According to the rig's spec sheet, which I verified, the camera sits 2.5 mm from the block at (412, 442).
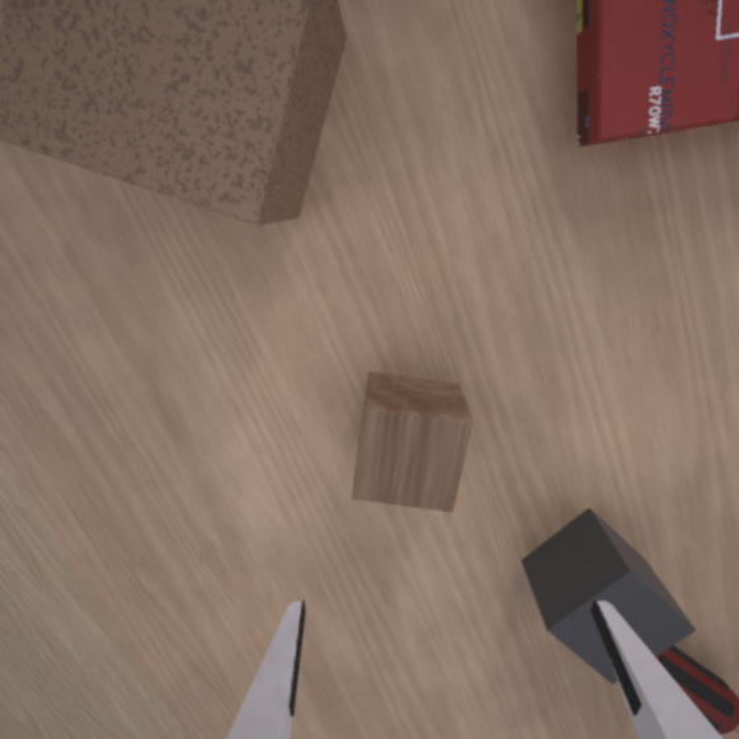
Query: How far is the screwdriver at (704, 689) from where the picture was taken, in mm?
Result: 235 mm
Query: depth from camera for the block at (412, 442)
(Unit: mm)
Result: Roughly 180 mm. The 2.5 mm figure must have the wrong number or unit.
